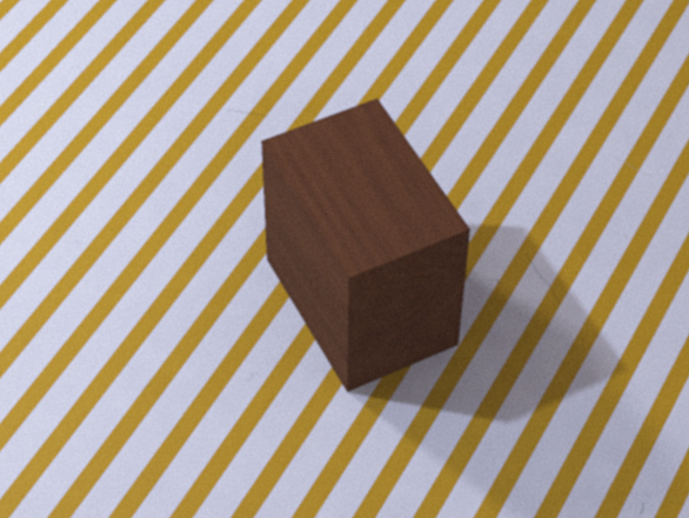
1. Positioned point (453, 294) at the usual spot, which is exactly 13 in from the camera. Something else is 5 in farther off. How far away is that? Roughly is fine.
Going by the figure you gave, it's 18 in.
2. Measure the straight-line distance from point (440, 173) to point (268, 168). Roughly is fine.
2 in
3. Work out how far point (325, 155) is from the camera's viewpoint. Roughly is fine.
13 in from the camera.
